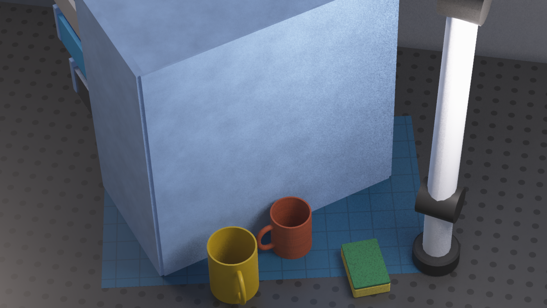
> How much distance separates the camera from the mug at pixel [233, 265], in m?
2.83 m
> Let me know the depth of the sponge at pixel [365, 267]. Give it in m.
2.92 m
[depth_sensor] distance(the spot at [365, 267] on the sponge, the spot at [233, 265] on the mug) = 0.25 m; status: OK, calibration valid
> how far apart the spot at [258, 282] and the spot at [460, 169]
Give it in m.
0.47 m
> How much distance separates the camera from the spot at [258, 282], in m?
2.93 m
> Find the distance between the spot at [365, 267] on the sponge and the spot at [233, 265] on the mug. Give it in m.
0.25 m
